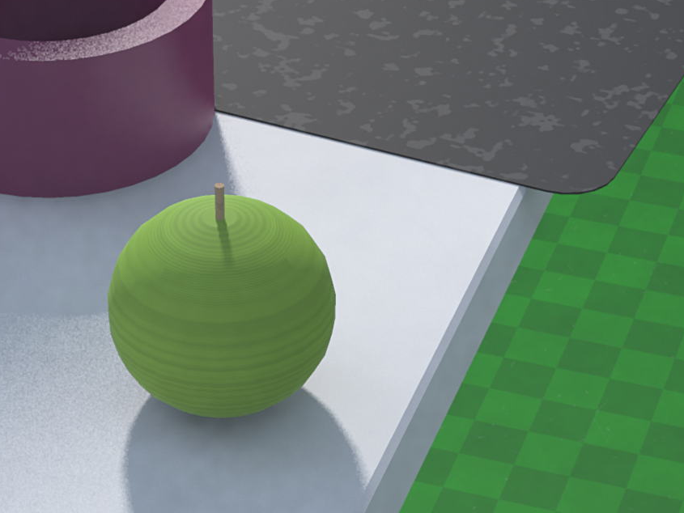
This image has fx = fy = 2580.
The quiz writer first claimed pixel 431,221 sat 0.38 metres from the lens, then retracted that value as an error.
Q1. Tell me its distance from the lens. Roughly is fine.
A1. 0.78 metres

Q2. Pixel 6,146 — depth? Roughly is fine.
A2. 0.78 metres

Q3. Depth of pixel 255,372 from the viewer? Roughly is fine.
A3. 0.67 metres

